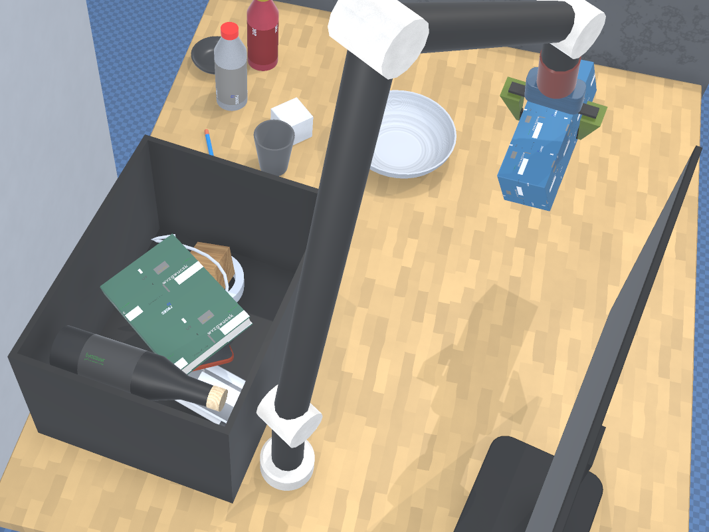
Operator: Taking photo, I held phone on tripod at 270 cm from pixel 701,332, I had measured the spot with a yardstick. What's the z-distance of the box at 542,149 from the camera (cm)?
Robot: 135.8 centimeters
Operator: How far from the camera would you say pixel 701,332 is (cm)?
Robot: 270 centimeters
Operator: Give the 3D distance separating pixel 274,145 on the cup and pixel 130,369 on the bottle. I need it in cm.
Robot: 59.1 centimeters
